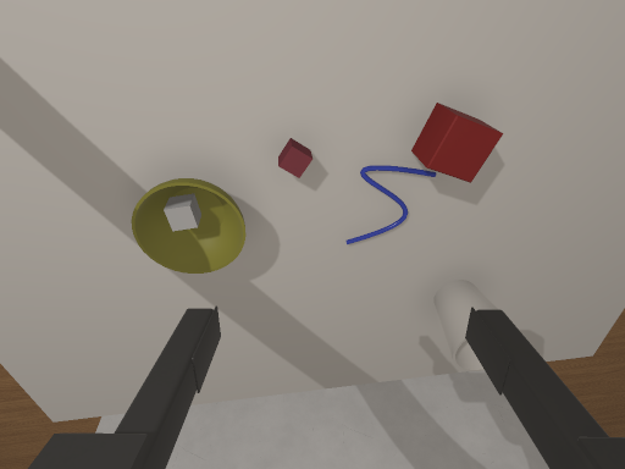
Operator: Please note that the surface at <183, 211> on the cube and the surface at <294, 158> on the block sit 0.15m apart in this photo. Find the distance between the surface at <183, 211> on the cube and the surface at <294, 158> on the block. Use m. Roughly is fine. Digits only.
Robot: 0.15
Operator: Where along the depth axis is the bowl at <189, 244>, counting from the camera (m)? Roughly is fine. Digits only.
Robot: 0.48
